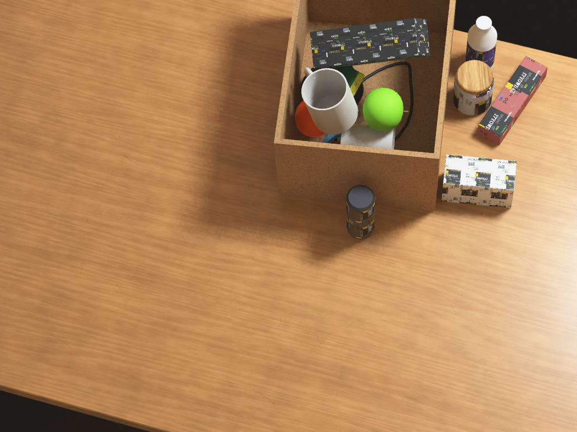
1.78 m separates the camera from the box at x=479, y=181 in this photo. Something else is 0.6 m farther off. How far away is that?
2.38 m
